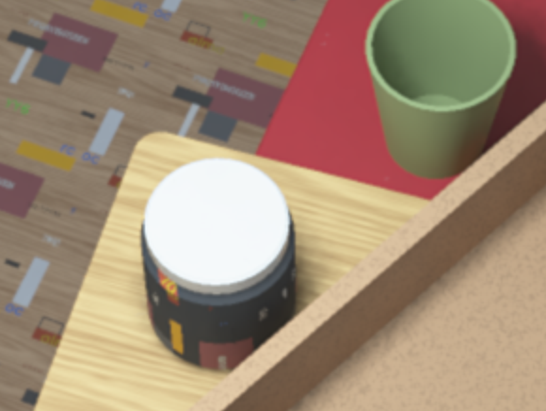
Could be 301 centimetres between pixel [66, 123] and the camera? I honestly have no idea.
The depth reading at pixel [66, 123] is 289 centimetres.
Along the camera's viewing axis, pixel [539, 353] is 171 centimetres out.
